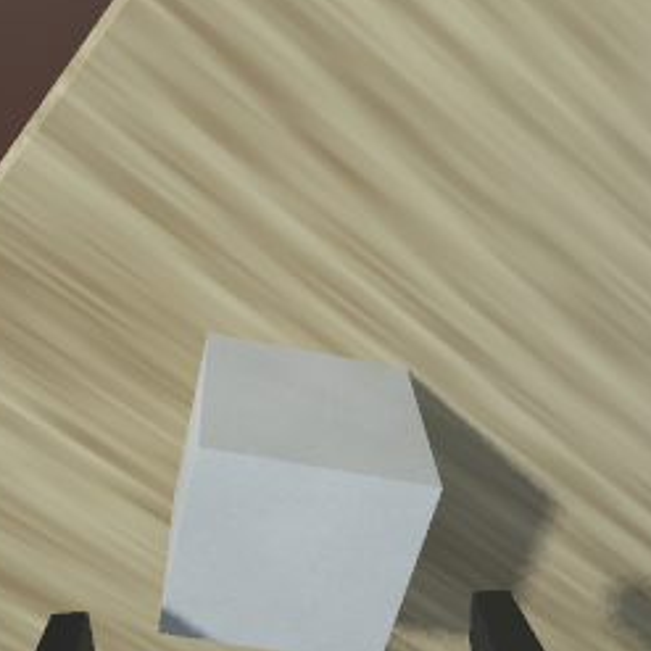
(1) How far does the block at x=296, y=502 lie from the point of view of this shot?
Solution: ~0.159 metres
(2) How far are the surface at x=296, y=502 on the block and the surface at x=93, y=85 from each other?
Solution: ~0.08 metres
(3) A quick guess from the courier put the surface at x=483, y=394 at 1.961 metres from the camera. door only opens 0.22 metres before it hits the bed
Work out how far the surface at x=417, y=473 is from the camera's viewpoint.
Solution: ~0.162 metres
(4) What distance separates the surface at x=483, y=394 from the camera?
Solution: ~0.2 metres
